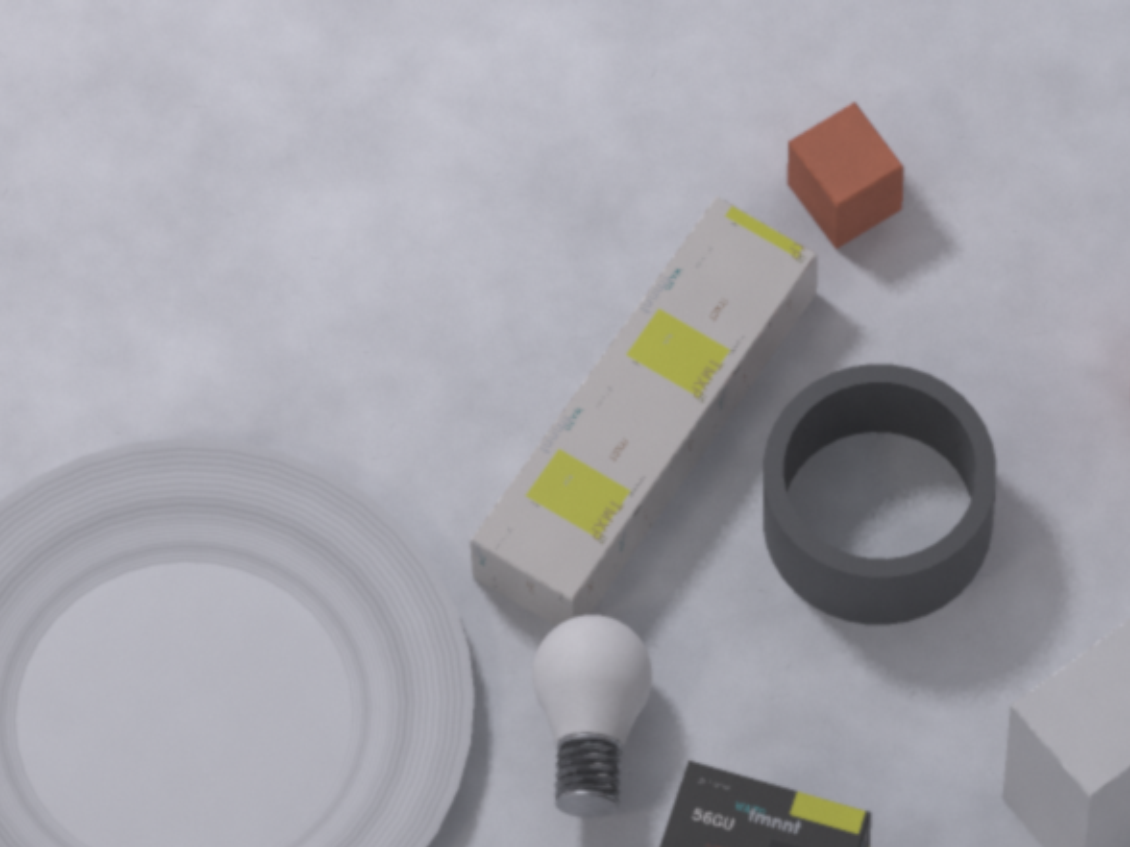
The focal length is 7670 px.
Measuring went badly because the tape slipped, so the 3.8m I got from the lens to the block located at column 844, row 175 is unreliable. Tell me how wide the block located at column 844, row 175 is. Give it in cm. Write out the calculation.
Distance from the camera ≈ 307.1 cm
Edges: (802, 201), (889, 148)
Apparent span = √((889 − 802)² + (201 − 148)²) = 102 px
Actual span = distance from the camera × apparent span ÷ focal length = 307.1 × 102 ÷ 7670 = 4.1 cm
